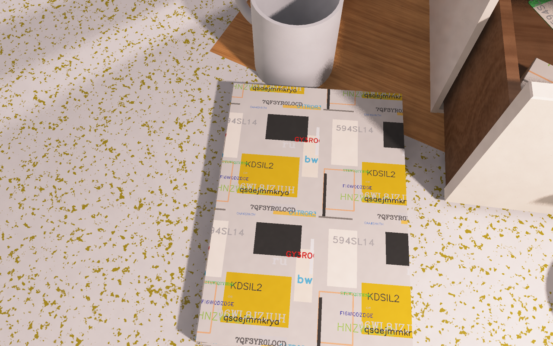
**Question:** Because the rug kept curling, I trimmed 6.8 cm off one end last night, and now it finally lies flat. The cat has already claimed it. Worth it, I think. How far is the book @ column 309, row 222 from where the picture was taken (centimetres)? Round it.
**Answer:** 37 cm.

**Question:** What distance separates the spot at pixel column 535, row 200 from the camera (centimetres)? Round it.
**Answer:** 37 cm.

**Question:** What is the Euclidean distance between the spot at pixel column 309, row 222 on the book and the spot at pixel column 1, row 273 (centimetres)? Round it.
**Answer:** 25 cm.

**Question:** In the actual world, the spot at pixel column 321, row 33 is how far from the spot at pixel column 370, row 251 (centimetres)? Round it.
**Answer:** 18 cm.

